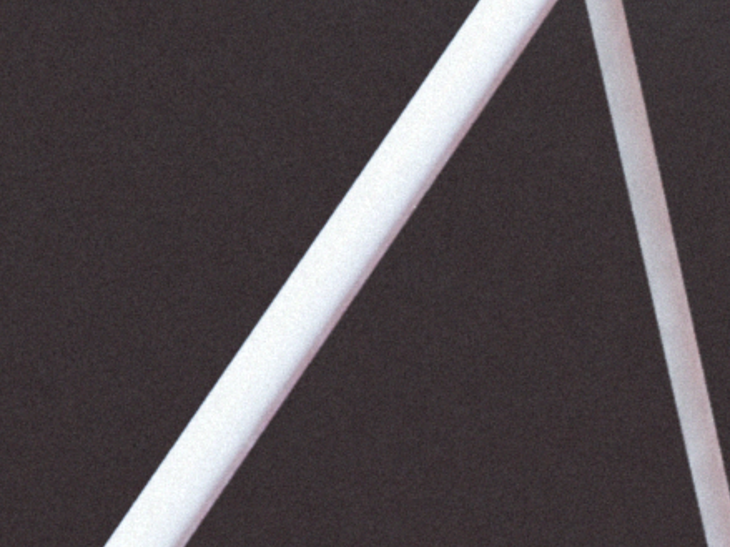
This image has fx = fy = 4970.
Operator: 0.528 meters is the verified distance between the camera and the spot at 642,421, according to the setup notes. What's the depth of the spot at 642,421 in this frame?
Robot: 0.528 meters
